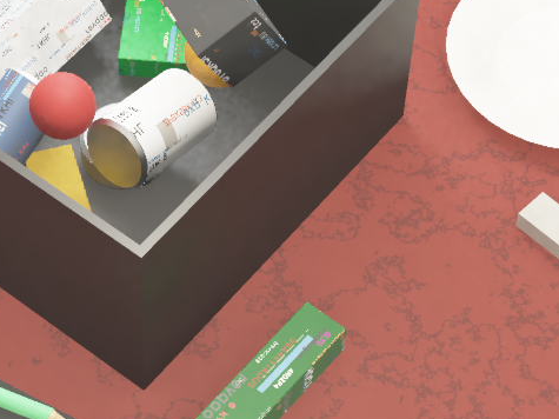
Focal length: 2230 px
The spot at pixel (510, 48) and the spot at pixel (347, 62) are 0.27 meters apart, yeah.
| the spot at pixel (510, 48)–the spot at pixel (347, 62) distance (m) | 0.27 |
